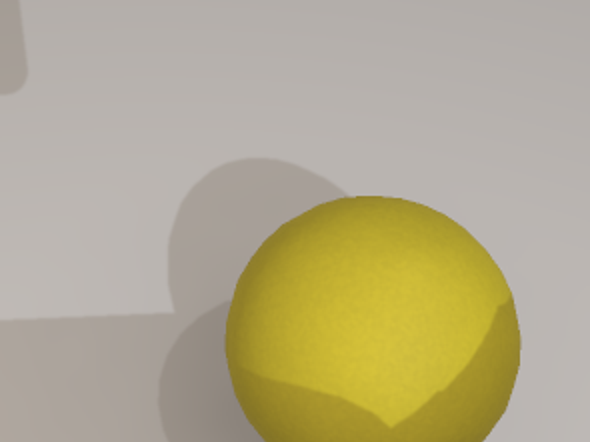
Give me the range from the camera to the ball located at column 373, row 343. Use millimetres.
125
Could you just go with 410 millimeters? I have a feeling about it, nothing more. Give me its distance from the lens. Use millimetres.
125
